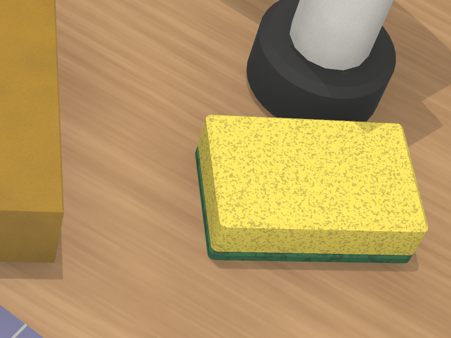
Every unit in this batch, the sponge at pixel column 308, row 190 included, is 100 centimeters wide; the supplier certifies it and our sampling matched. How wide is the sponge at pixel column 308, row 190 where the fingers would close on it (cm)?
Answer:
About 6.7 centimeters, going by the photo. Is 100 centimeters a typo?
